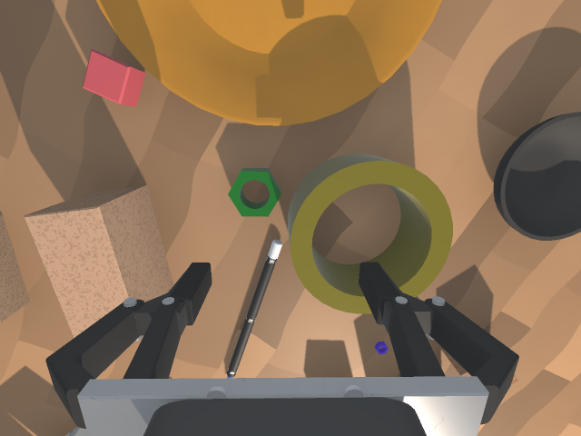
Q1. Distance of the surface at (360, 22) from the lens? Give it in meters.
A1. Somewhere near 0.183 meters.

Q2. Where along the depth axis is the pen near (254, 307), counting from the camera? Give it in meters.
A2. It's roughly 0.24 meters from the lens.

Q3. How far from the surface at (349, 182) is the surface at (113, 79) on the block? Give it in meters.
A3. Roughly 0.151 meters in a straight line.

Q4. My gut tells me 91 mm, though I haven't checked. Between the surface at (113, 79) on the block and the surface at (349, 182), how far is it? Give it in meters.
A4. 0.151 meters or so.

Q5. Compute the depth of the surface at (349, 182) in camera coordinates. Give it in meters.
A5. Around 0.172 meters.

